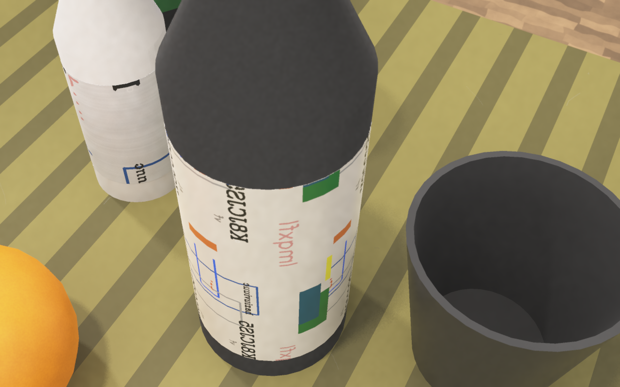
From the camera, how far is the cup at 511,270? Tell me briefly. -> Looks like 33.9 cm.
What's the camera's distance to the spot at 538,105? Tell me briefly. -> I'd estimate 43.8 cm.
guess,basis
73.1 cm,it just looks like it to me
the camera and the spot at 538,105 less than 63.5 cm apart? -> Yes
